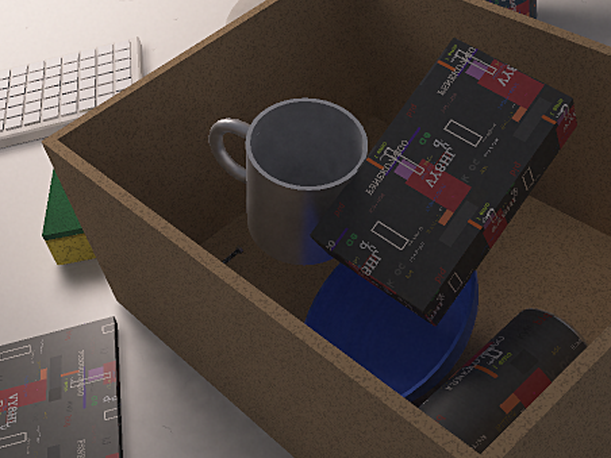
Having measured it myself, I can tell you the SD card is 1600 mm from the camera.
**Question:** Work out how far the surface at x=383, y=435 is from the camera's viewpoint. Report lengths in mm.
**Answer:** 503

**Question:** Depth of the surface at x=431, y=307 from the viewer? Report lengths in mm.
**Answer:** 603

